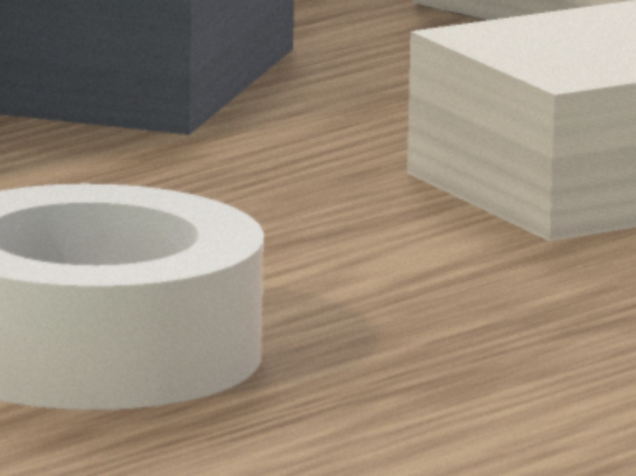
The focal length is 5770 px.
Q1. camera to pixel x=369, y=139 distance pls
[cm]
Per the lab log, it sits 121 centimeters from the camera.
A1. 121 centimeters

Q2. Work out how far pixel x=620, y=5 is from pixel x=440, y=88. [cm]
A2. ~5.2 centimeters

